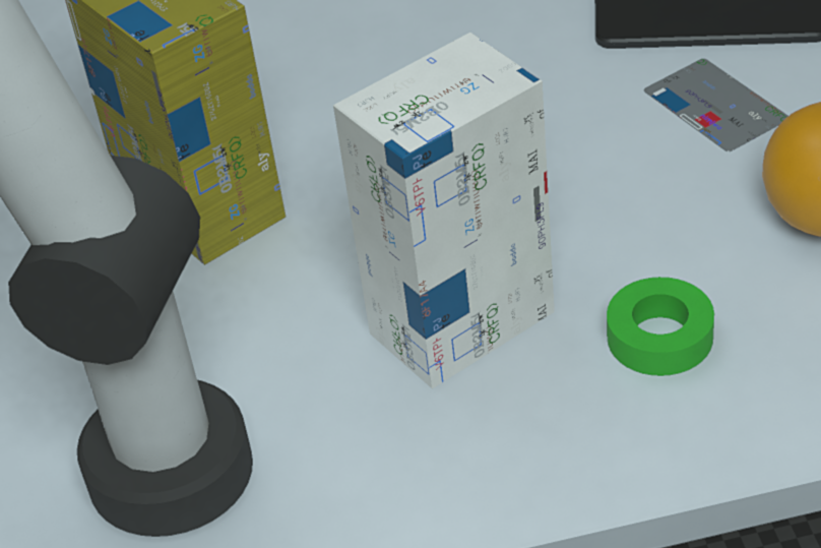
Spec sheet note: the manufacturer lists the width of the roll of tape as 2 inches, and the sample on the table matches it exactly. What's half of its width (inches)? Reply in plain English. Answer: It works out to 1 inch.
